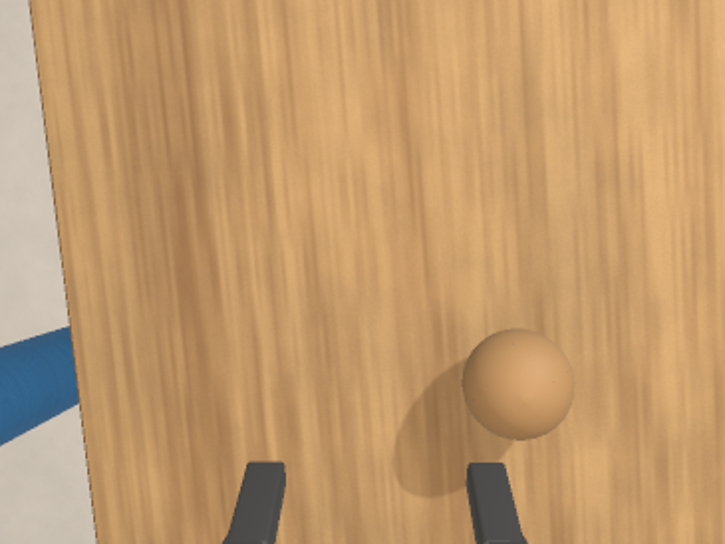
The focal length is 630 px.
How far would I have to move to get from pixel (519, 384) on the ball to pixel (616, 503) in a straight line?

Looks like 9 centimeters.

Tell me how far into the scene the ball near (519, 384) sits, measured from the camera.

Close to 22.2 centimeters.

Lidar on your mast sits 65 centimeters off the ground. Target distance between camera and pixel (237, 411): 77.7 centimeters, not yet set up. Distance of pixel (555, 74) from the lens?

The depth is 25.2 centimeters.

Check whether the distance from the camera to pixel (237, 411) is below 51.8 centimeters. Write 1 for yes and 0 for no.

1

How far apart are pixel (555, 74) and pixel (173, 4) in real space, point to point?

Estimated: 15.9 centimeters.

